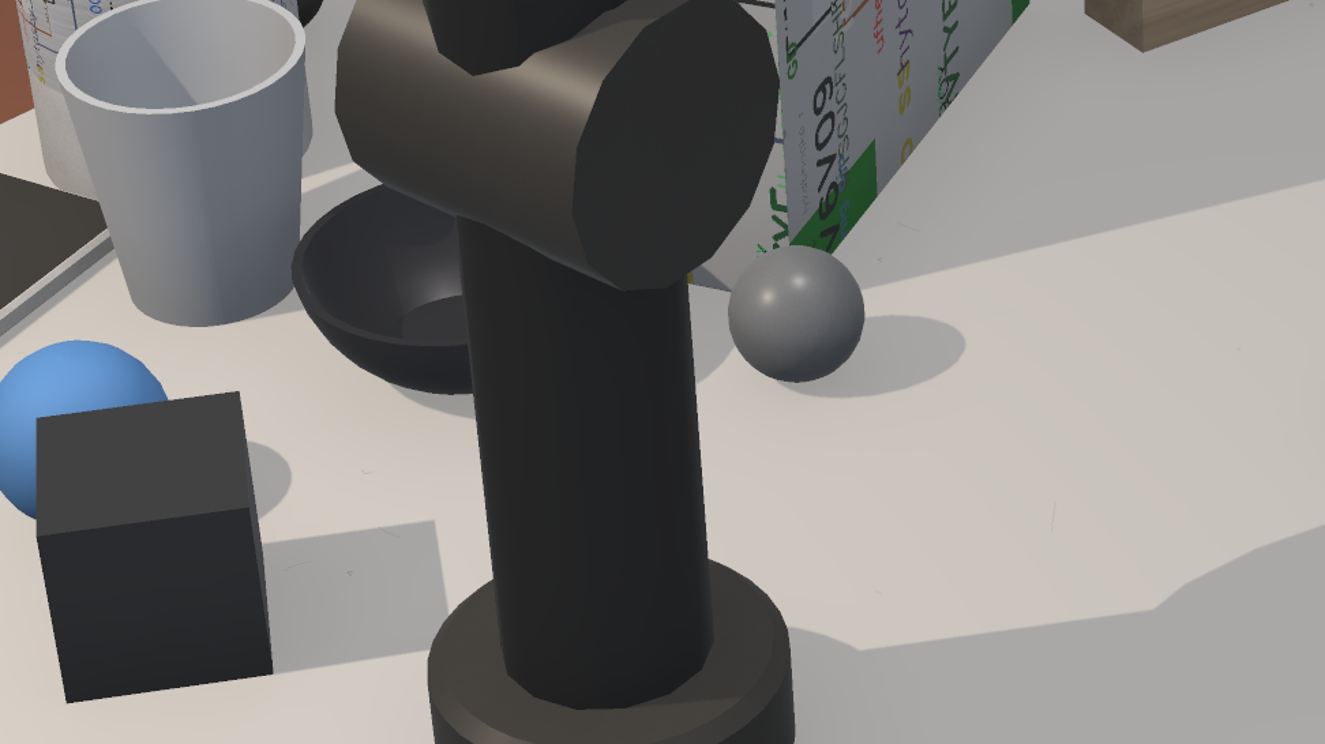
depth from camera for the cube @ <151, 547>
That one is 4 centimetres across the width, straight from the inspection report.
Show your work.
Real span ≈ 4.0 cm (from the question)
Endpoints: (41, 562), (259, 531)
Span in the image = √((259 - 41)² + (562 - 531)²) = 220 px
Focal length ≈ 3940 px
Depth = focal length · real span / span in the image = 3940 · 4.0 / 220 = 71.6 cm
